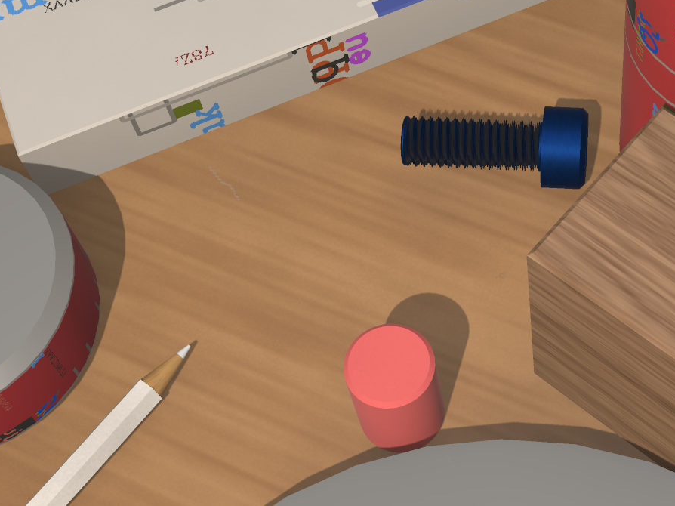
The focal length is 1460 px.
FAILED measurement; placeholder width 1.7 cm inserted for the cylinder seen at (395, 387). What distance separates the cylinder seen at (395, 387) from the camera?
38.6 cm or so.
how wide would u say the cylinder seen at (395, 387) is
2.4 cm
